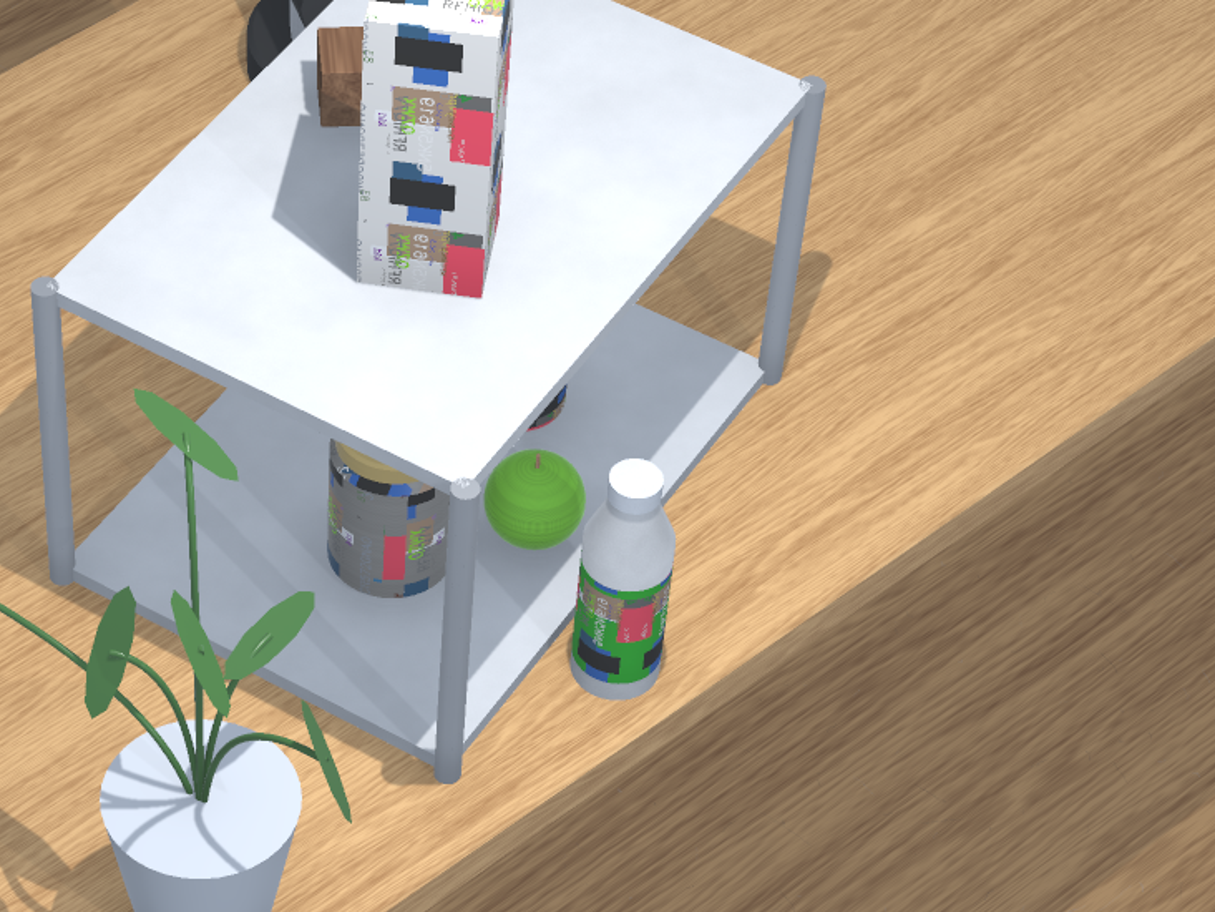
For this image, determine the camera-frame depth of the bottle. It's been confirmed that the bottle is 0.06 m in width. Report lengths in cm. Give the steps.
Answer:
Actual size = 6.0 cm (given)
Opposite edges: (580, 574), (669, 584)
Size in pixels = sqrt((669 - 580)^2 + (584 - 574)^2) = 90 px
Focal length ≈ 3660 px
Depth = focal length * actual size / size in pixels = 3660 * 6.0 / 90 = 244.0 cm
